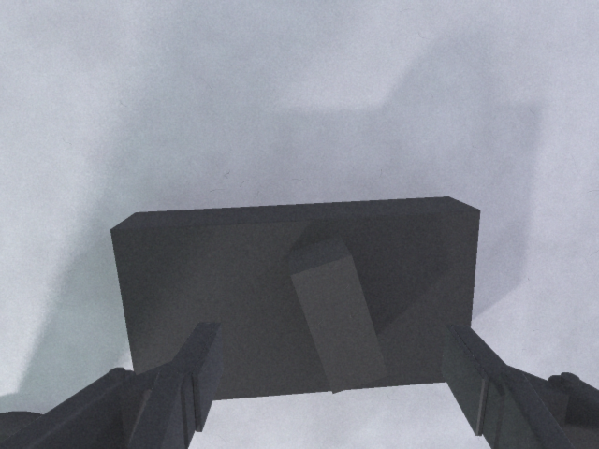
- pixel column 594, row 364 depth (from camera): 314 mm
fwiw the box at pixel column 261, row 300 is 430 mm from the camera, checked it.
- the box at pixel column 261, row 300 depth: 430 mm
